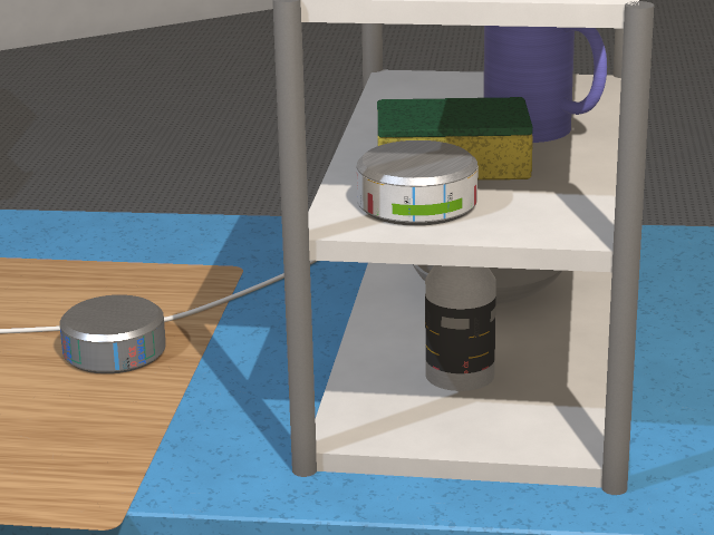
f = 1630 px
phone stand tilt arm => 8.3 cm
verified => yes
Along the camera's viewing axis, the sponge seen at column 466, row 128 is 118.3 cm out.
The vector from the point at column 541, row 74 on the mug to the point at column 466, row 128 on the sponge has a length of 10.3 cm.
